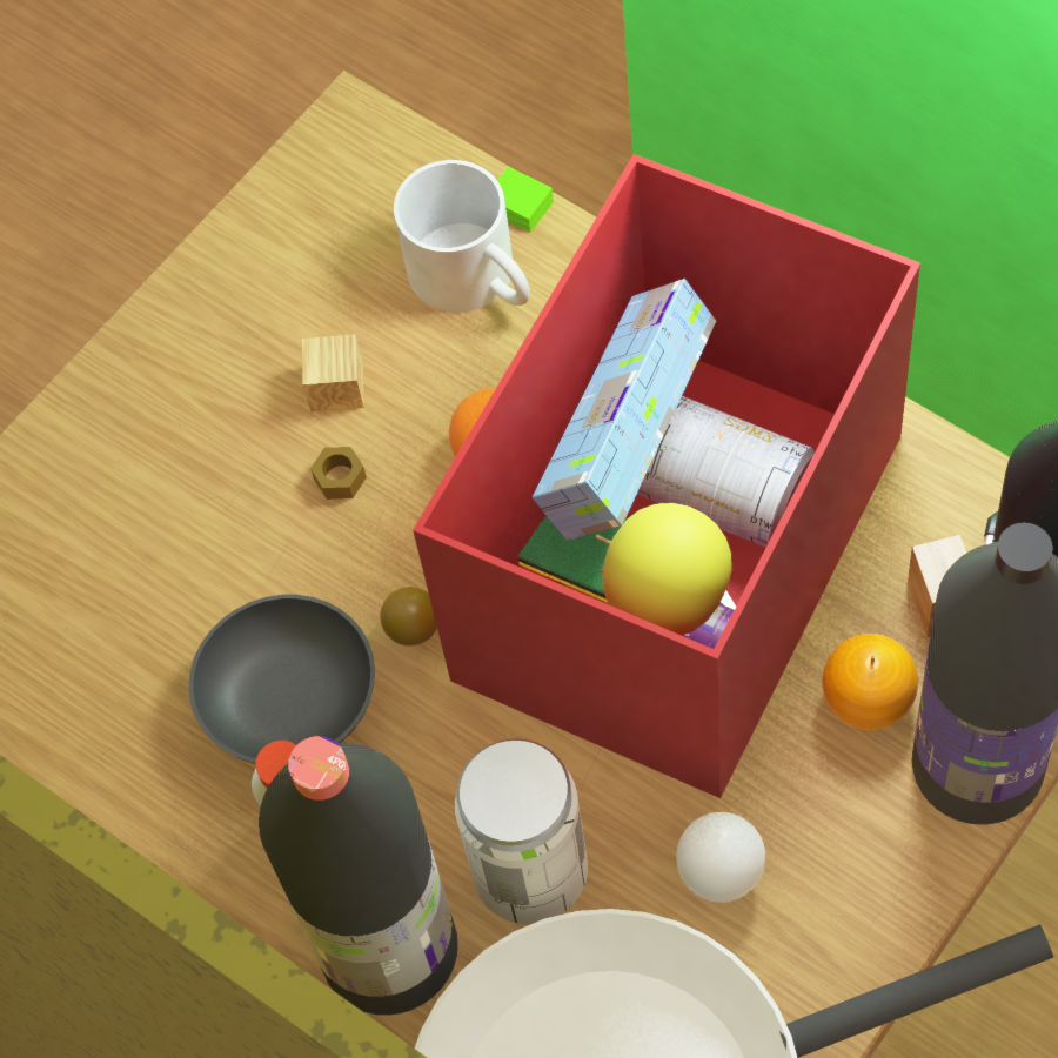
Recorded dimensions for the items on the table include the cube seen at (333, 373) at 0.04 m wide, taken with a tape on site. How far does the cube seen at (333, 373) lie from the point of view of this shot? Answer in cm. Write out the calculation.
Real size ≈ 4.0 cm (as stated)
Edge pixels: (302, 375), (362, 371)
Apparent size = sqrt((362 - 302)^2 + (375 - 371)^2) = 60 px
Focal length ≈ 2540 px
Distance from the camera = focal length * real size / apparent size = 2540 * 4.0 / 60 = 169.3 cm
